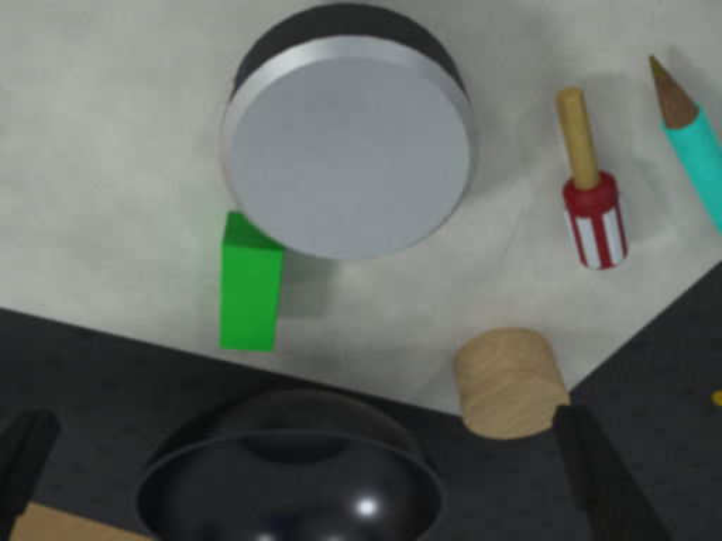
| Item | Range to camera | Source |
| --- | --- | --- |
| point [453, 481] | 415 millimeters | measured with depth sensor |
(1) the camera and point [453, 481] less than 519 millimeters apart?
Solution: yes
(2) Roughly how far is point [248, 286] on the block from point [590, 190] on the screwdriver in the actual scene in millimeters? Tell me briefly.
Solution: Straight line: 139 millimeters.
